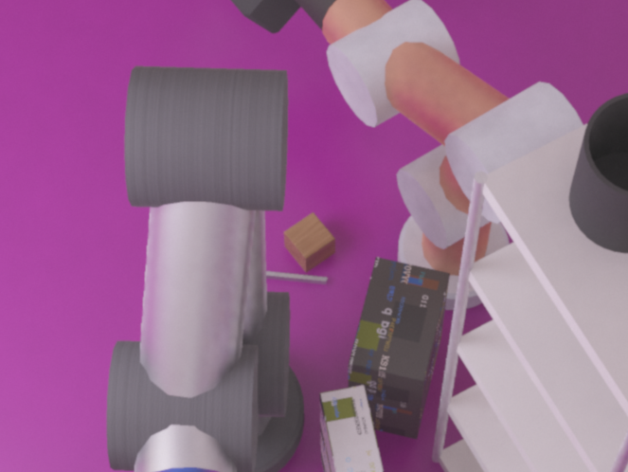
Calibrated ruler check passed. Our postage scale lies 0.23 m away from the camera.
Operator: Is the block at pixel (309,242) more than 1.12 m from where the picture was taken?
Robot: Yes
